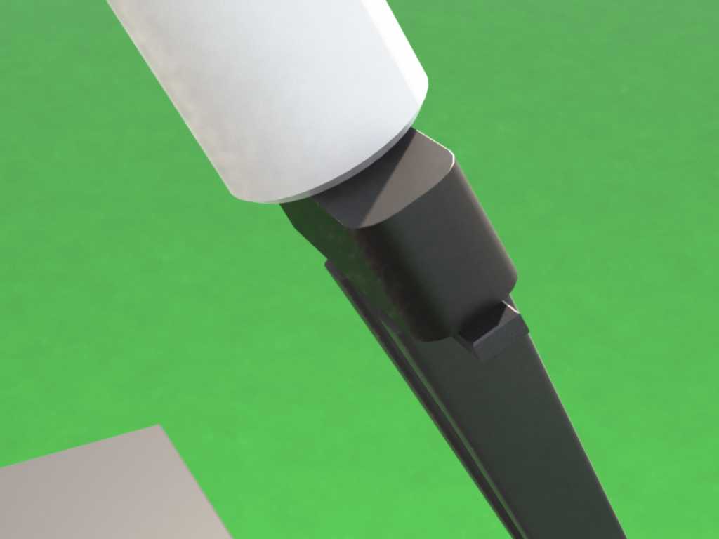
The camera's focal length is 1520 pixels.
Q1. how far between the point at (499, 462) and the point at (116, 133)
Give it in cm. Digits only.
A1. 277

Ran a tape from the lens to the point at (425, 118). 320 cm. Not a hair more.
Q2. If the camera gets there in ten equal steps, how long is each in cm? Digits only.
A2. 32

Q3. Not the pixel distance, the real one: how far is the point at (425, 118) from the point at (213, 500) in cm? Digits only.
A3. 130

